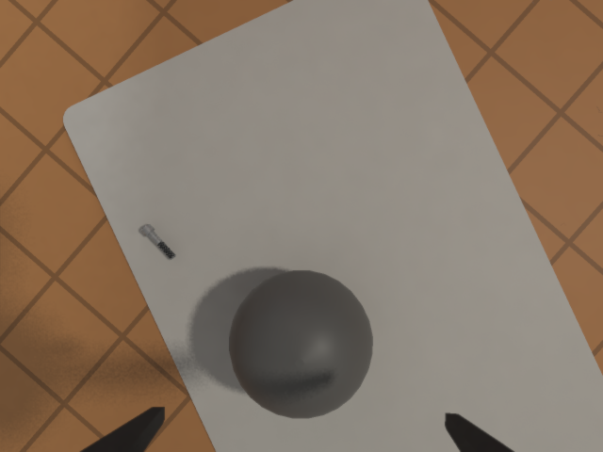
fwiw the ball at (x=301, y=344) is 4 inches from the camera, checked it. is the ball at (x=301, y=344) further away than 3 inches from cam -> yes
